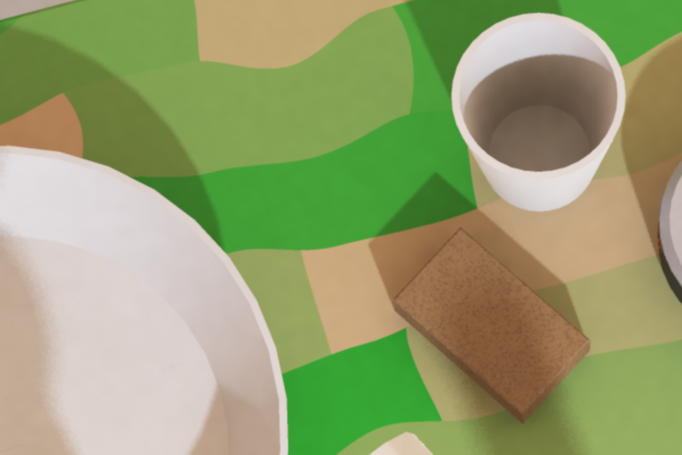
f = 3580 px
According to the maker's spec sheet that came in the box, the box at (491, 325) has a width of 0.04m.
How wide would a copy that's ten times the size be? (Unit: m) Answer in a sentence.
It works out to 0.4m.
